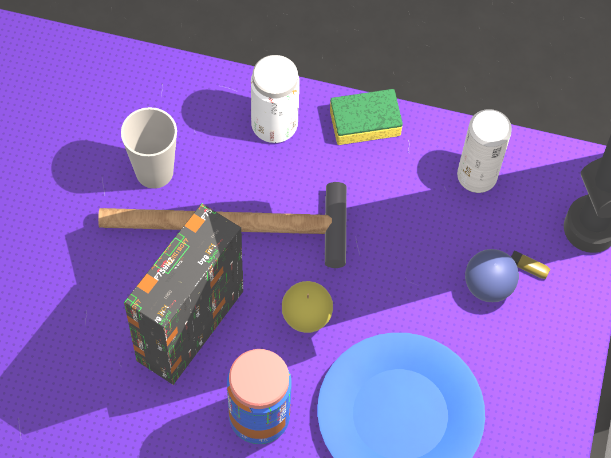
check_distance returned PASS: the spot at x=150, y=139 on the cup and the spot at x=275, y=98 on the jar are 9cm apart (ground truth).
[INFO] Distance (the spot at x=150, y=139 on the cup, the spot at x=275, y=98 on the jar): 9cm.
